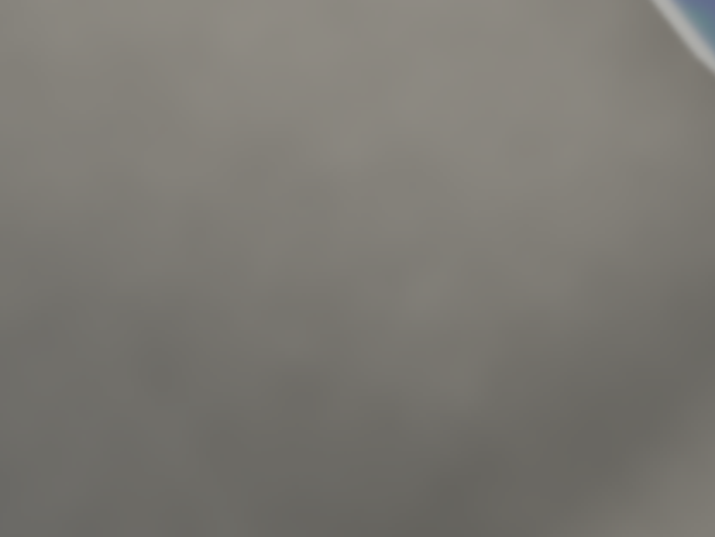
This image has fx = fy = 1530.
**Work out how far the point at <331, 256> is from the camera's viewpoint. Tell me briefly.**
Relative to the camera, the point at <331, 256> sits at a depth of 13.5 centimeters.

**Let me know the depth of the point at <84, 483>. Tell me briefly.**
The point at <84, 483> sits 14.2 centimeters from the camera.

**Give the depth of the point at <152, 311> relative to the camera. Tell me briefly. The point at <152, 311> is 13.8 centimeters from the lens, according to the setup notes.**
The camera is separated from the point at <152, 311> by 13.8 centimeters.

